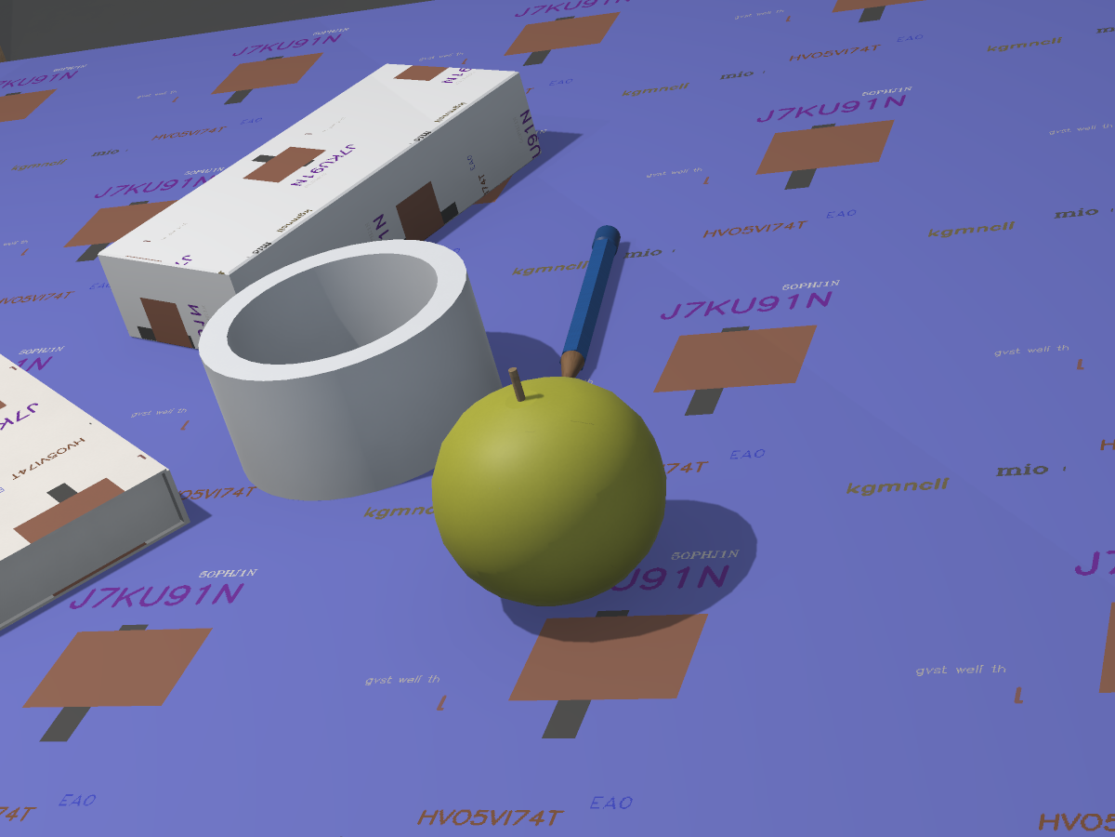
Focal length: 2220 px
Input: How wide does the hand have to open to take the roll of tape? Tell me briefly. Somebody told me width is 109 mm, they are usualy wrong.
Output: Just about 94 mm.
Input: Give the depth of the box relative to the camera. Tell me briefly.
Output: The depth is 882 mm.
